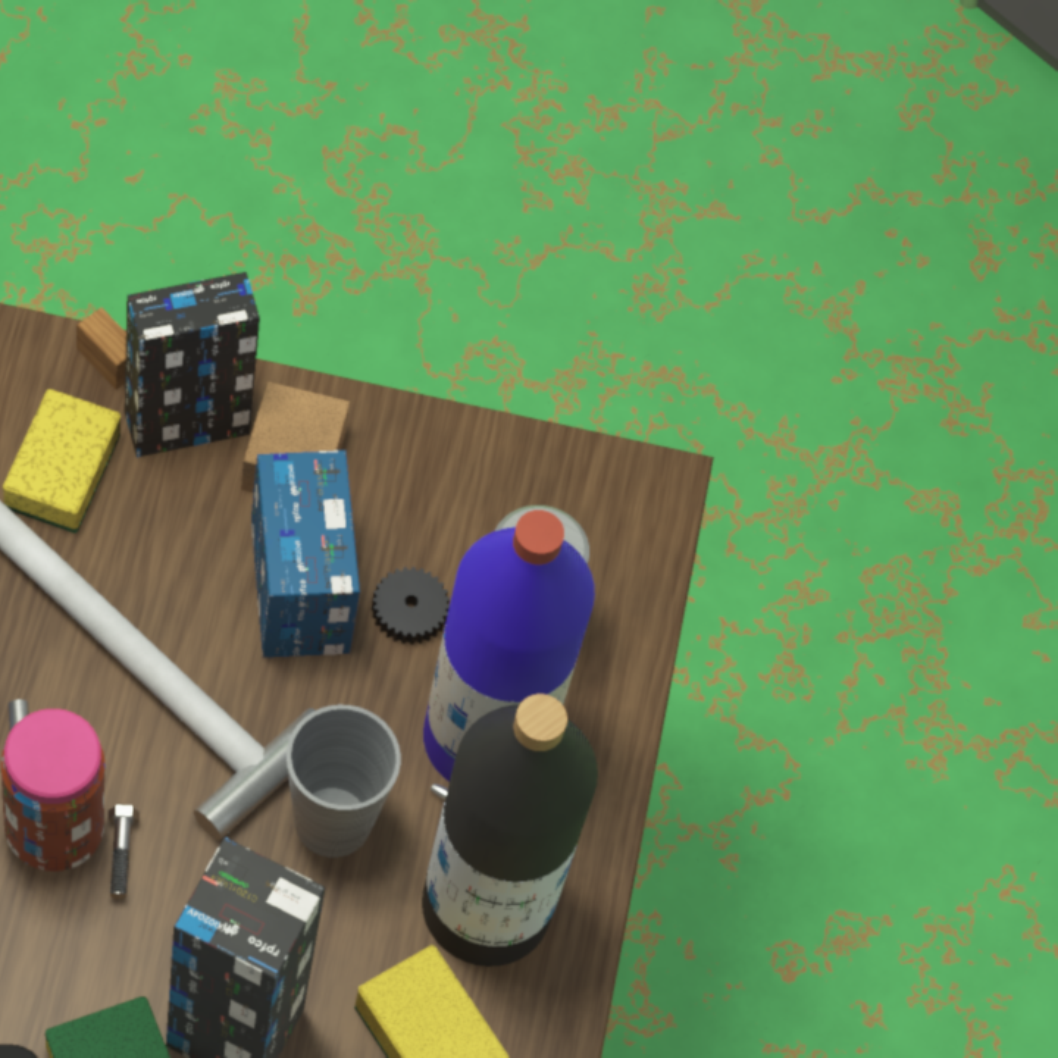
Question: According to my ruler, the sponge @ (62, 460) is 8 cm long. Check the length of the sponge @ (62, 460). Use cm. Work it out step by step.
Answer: Physical span = 8.0 cm, as given
There's nothing to calculate: the length is 8.0 cm.
